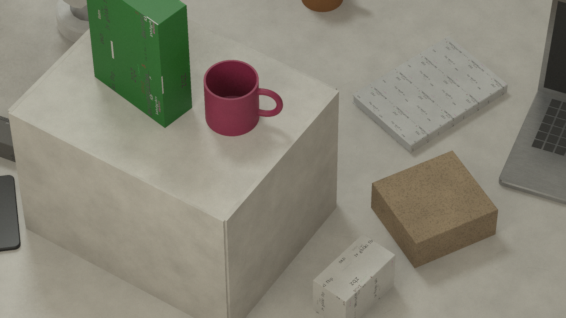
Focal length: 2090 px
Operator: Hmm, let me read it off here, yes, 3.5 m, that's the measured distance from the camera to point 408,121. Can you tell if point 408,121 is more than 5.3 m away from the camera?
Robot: no
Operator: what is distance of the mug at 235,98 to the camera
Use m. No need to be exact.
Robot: 3.1
